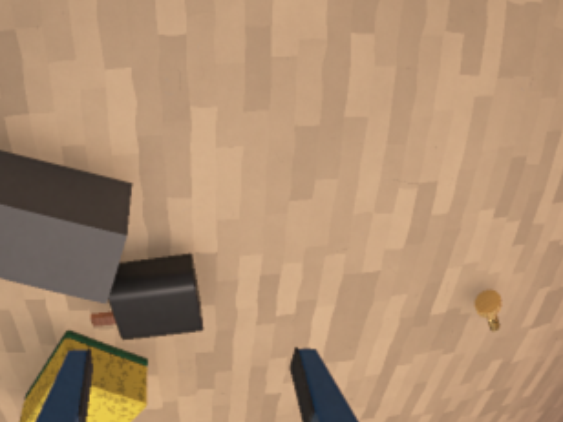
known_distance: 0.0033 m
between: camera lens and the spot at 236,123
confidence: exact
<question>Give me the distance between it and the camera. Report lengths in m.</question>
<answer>0.0033 m can't be right. It looks like about 0.221 m.</answer>
